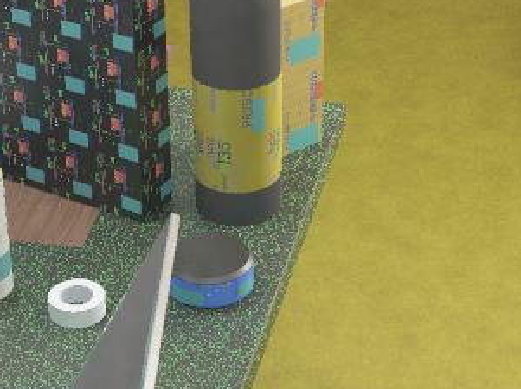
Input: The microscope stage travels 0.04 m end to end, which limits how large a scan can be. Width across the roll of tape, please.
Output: 0.05 m, roughly.
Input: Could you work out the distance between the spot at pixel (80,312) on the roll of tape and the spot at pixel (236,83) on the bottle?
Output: approx 0.26 m
